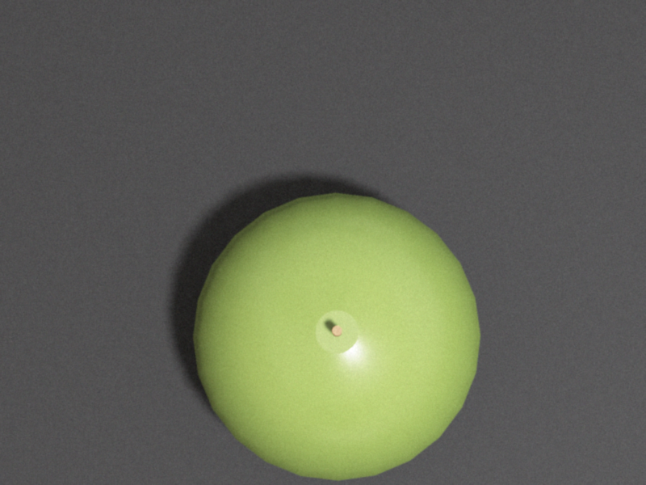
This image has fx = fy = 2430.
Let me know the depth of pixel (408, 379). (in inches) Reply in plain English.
The camera is separated from pixel (408, 379) by 25.2 inches.
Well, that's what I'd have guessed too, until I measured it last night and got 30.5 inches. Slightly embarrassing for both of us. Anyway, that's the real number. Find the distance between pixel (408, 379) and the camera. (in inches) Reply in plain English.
The range from the camera to pixel (408, 379) is 30.5 inches.
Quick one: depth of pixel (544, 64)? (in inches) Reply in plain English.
Seen from the camera, pixel (544, 64) lies at a depth of 34 inches.
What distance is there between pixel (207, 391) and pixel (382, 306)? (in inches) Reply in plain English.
Measured in 3D, the distance from pixel (207, 391) to pixel (382, 306) is 2.8 inches.
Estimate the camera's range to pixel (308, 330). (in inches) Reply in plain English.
Along the camera's viewing axis, pixel (308, 330) is 30.3 inches out.
